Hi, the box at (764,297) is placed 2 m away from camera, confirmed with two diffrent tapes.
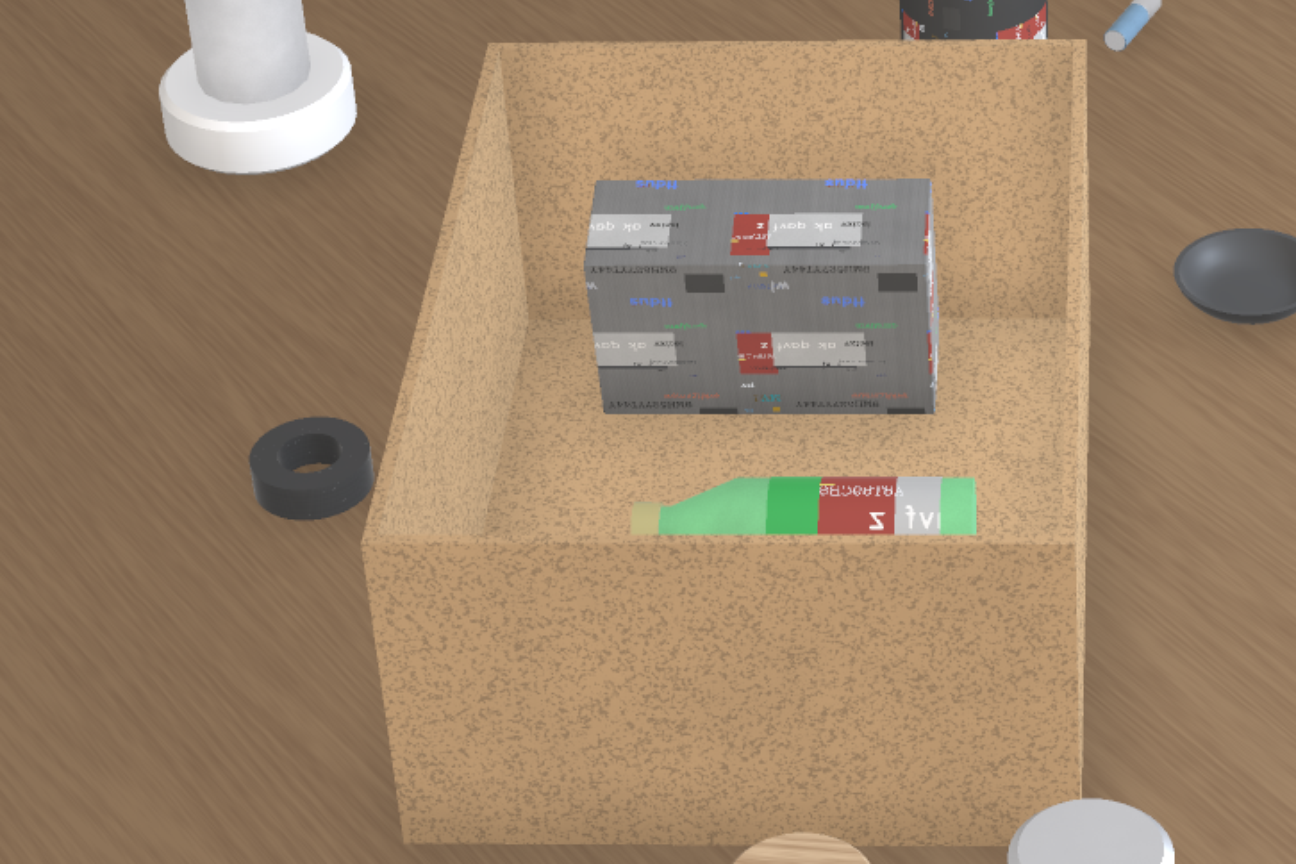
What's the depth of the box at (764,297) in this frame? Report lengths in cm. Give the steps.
Distance from the camera: about 200.0 cm (your figure)
There's nothing to calculate: the depth is 200.0 cm.
